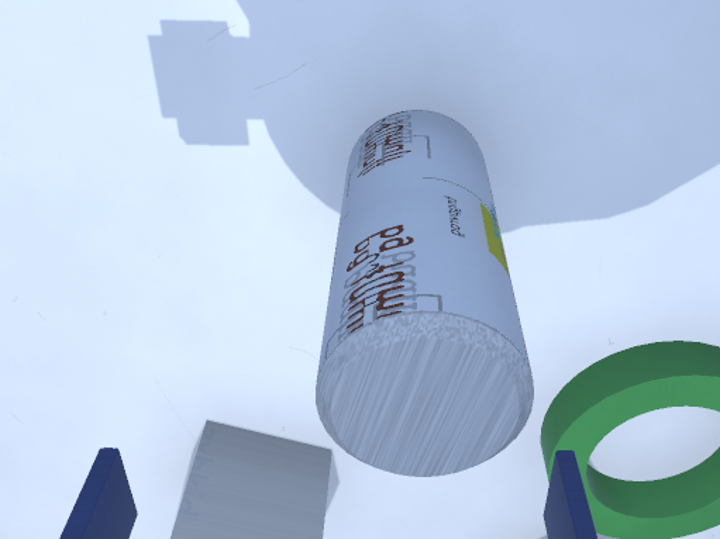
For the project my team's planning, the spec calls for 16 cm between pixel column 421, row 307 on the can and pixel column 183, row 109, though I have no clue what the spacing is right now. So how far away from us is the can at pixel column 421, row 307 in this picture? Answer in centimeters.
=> 16.4
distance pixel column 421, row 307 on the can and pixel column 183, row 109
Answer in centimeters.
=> 15.3
